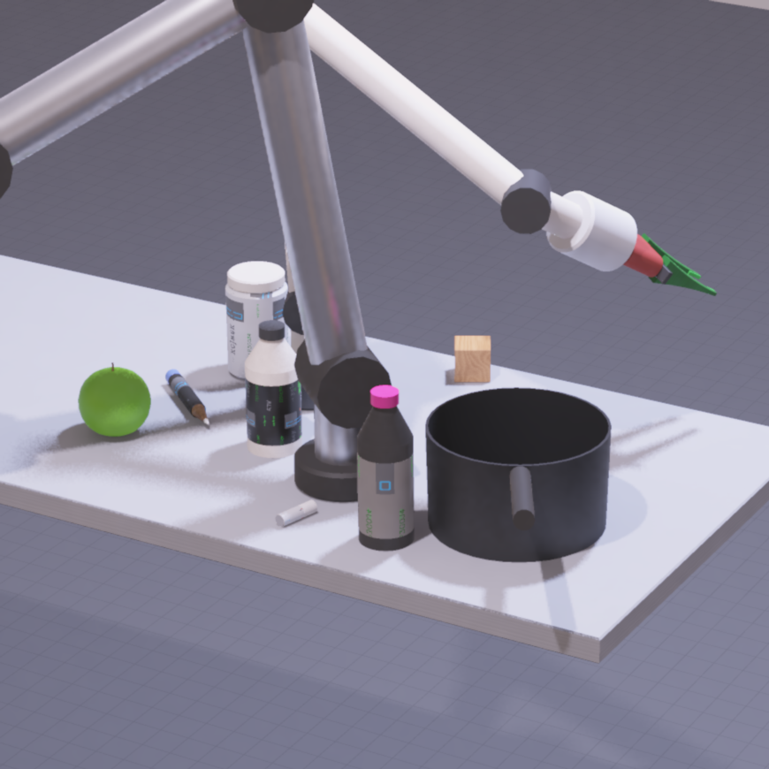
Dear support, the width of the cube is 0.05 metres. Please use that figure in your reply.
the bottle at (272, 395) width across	0.07 metres
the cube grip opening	0.05 metres
